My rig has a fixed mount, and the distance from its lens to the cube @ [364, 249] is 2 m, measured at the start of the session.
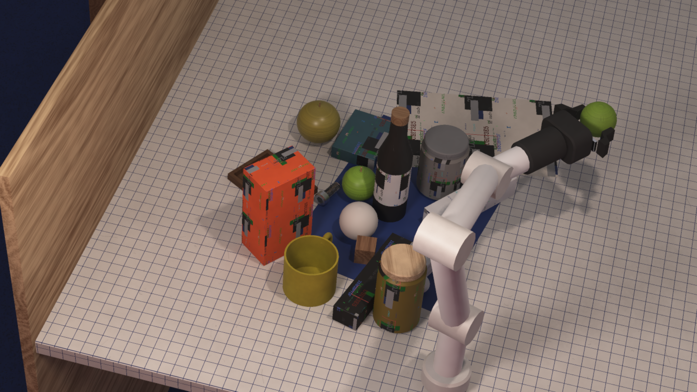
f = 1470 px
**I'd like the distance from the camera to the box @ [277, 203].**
~1.93 m

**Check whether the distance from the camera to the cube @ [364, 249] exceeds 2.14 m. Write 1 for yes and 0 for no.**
0

